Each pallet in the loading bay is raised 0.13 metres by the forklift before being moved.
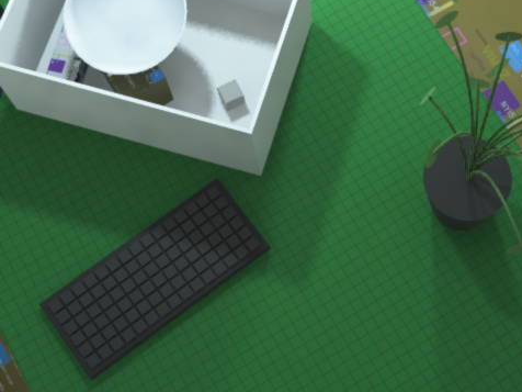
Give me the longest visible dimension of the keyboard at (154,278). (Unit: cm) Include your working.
Distance from the camera ≈ 158.0 cm
Endpoints: (65, 342), (245, 214)
Span in pixels = √((245 - 65)² + (342 - 214)²) = 221 px
Focal length ≈ 1130 px
Physical span = distance from the camera × span in pixels / focal length = 158.0 × 221 / 1130 = 30.9 cm
